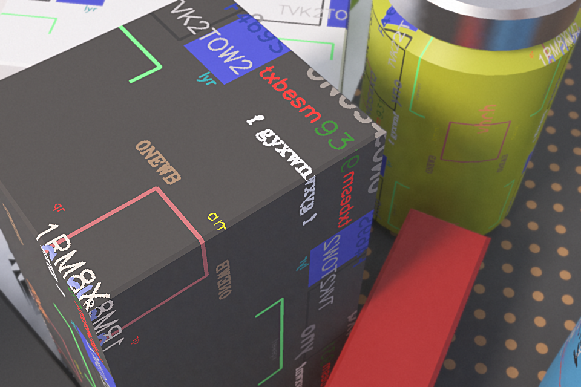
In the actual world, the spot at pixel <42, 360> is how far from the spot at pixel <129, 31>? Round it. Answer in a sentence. The Euclidean distance from the spot at pixel <42, 360> to the spot at pixel <129, 31> measures 0.13 m.
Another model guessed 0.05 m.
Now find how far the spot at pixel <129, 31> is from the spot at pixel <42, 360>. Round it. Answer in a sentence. The straight-line distance between the spot at pixel <42, 360> and the spot at pixel <129, 31> is 0.13 m.
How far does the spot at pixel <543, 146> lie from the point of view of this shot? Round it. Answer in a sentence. The camera is separated from the spot at pixel <543, 146> by 0.33 m.
